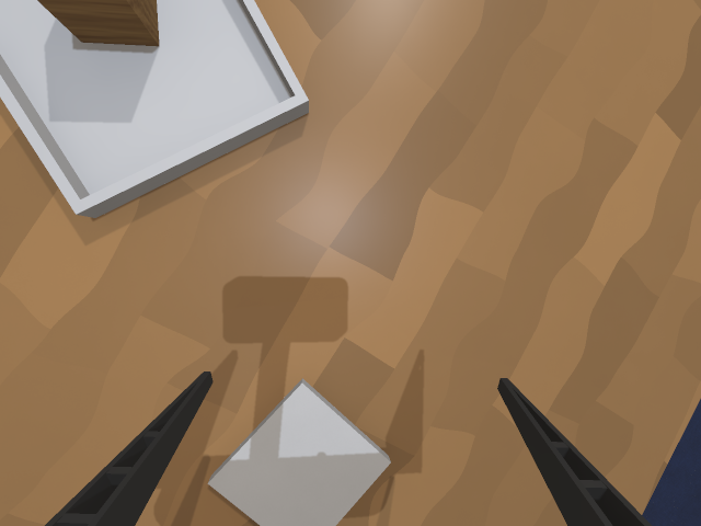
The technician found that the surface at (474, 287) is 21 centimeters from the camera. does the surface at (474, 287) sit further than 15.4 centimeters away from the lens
Yes
